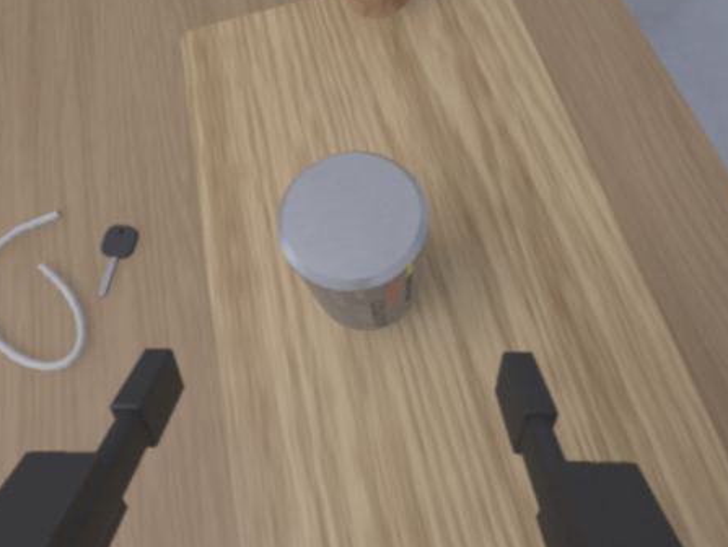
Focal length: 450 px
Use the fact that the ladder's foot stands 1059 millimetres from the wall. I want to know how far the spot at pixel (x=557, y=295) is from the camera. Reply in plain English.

Relative to the camera, the spot at pixel (x=557, y=295) sits at a depth of 302 millimetres.

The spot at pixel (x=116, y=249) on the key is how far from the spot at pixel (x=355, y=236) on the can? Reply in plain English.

Between the spot at pixel (x=355, y=236) on the can and the spot at pixel (x=116, y=249) on the key, the distance is 227 millimetres.

